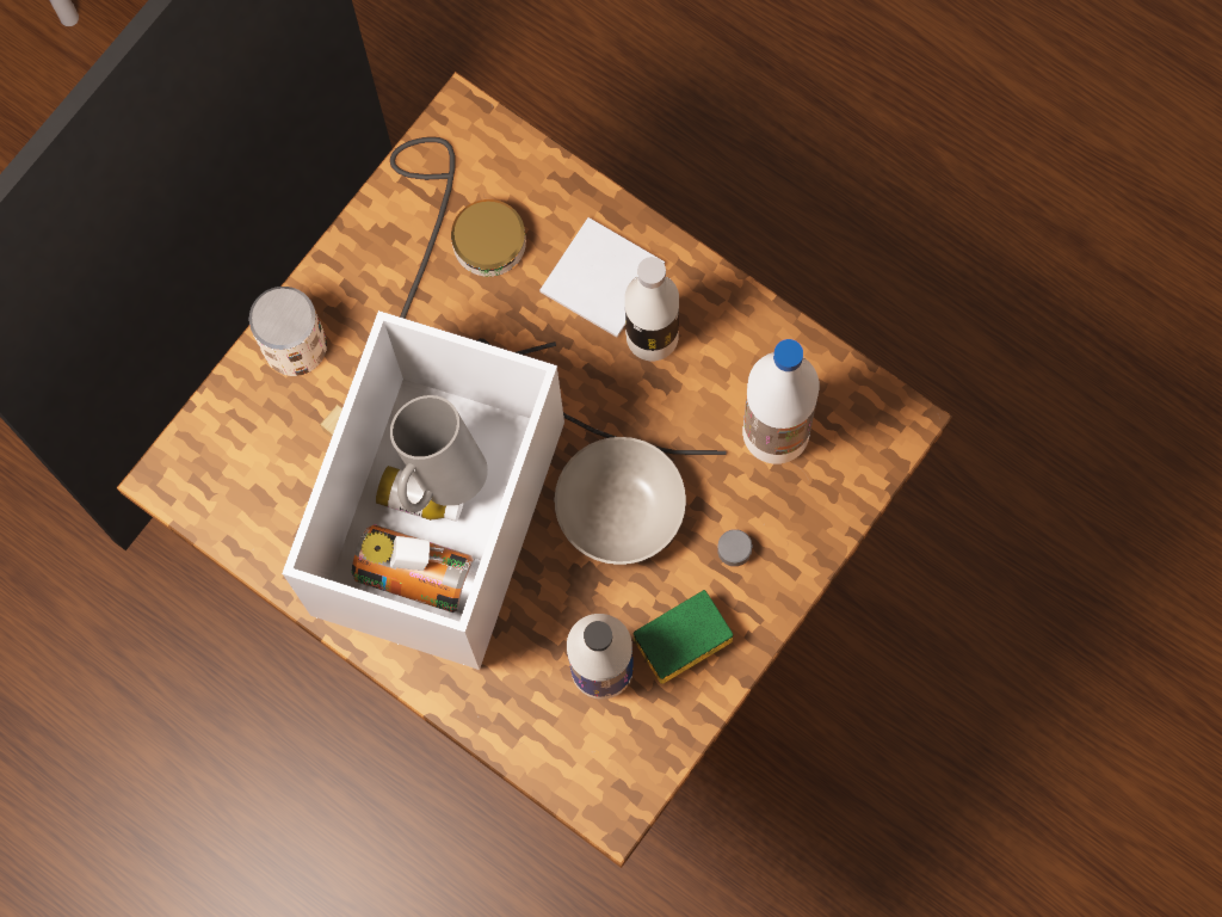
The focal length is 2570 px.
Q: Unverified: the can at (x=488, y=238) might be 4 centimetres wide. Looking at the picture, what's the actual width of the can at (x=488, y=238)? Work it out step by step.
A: Distance from the camera ≈ 295.3 cm
Edge pixels: (451, 238), (525, 238)
Size in the image = 525 - 451 = 74 px
Real size = distance from the camera * size in the image / focal length = 295.3 * 74 / 2570 = 8.5 cm
